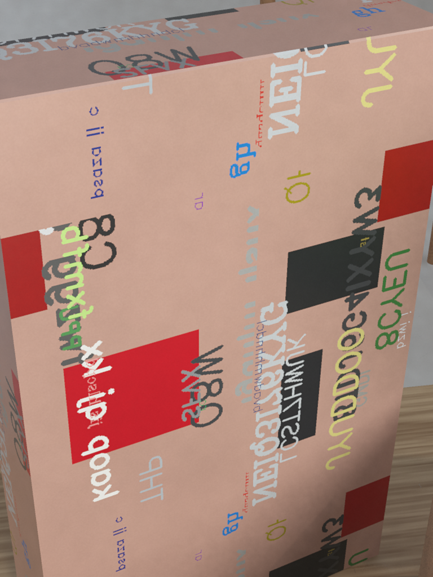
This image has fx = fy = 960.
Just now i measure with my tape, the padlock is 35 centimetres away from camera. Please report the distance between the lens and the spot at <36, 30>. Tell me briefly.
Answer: Close to 336.3 centimetres.
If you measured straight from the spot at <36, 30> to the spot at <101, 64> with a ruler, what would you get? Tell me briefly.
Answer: Somewhere around 320.3 centimetres.
